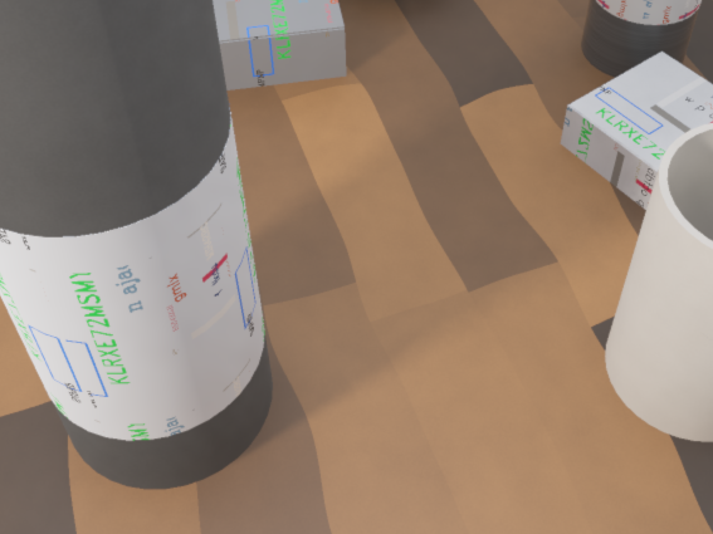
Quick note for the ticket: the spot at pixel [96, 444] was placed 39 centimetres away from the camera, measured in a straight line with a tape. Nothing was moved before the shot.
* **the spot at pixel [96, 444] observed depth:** 39 centimetres
